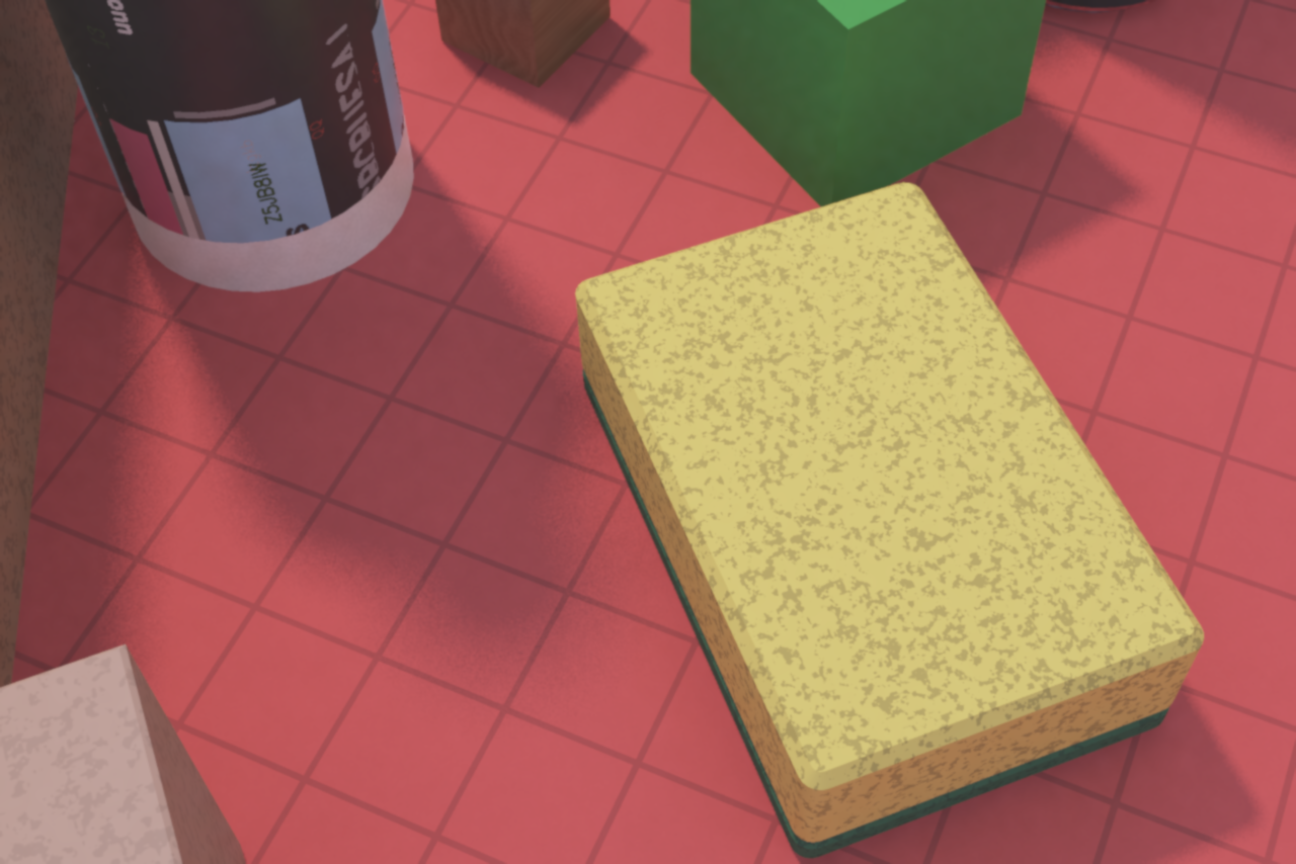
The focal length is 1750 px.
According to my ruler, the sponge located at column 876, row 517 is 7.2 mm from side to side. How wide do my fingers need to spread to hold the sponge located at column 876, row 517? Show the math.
7.2 mm can't be right, so I'll go by the picture.
Distance from the camera ≈ 29.6 cm
Opposite edges: (675, 591), (1065, 416)
Size in pixels = √((1065 − 675)² + (591 − 416)²) = 427 px
Actual size = distance from the camera × size in pixels / focal length = 29.6 × 427 / 1750 = 7.2 cm
